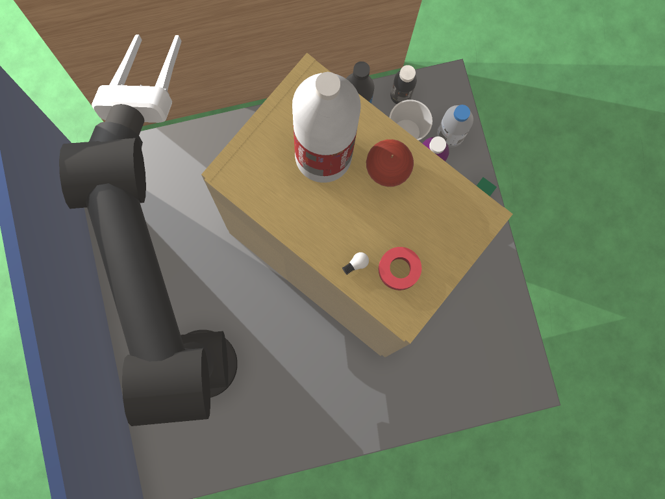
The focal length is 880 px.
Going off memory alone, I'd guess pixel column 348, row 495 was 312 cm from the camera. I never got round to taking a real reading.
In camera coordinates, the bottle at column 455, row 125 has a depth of 171 cm.
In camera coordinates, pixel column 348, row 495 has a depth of 237 cm.
